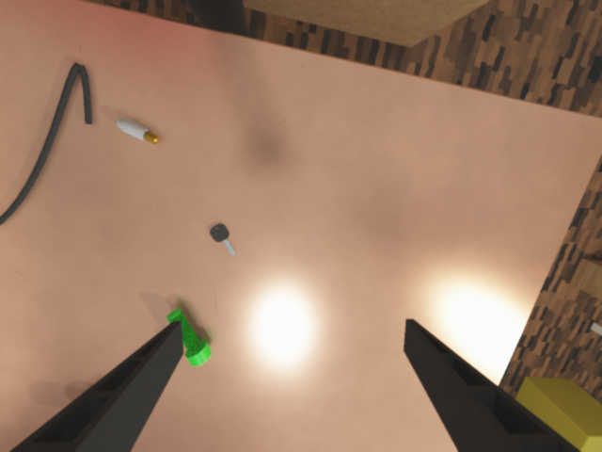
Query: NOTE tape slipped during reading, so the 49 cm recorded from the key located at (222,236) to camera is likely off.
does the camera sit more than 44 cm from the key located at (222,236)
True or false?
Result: false
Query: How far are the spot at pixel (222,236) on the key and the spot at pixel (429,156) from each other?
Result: 28 cm
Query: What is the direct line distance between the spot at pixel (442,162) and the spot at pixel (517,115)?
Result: 11 cm
